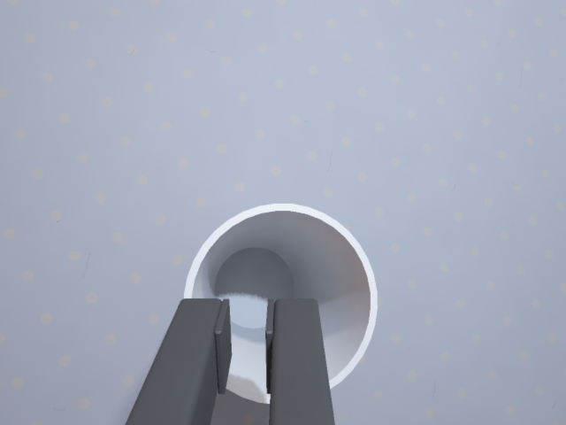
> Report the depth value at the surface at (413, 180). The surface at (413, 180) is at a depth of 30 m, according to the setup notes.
Roughly 30.4 centimetres. The 30 m figure must have the wrong number or unit.
